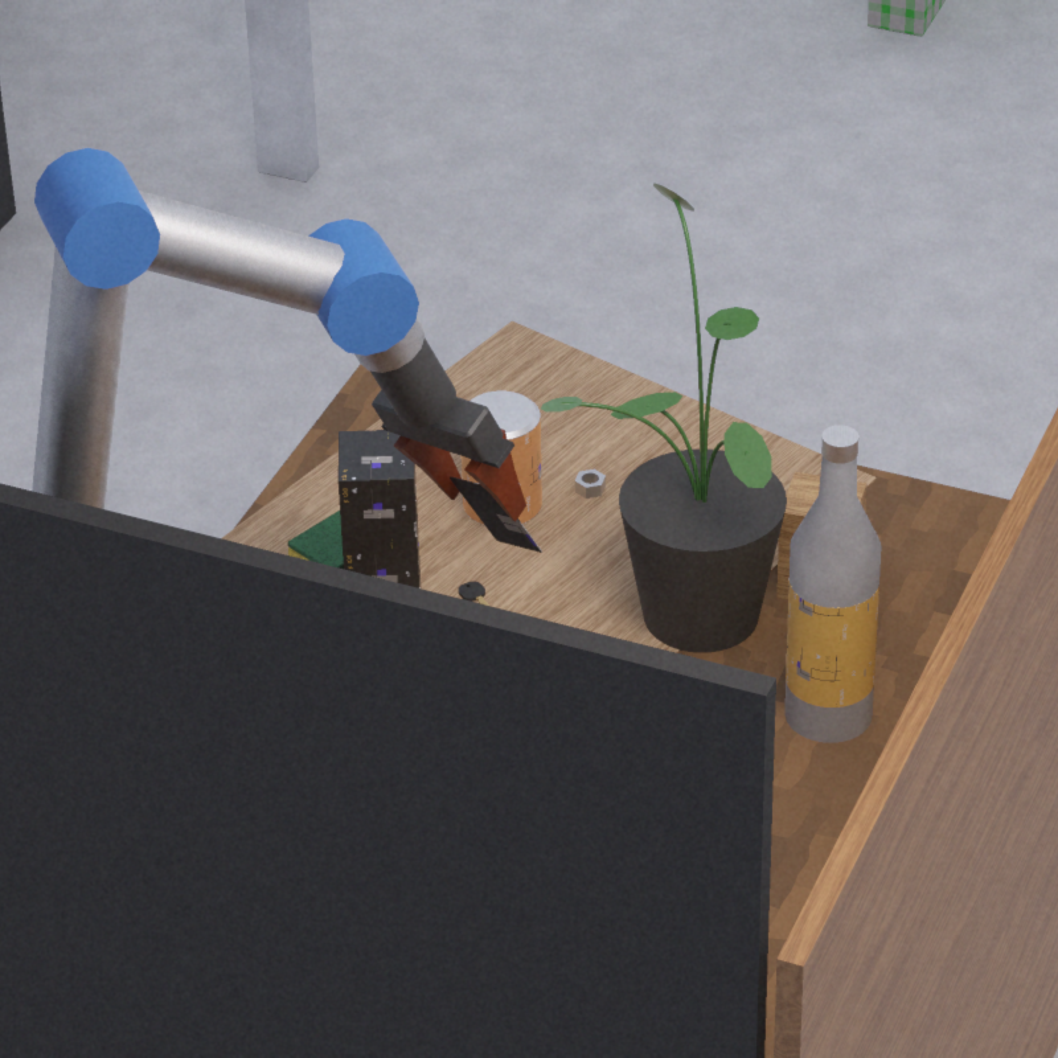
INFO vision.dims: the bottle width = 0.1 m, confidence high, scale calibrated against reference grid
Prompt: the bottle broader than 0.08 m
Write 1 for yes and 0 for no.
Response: 1

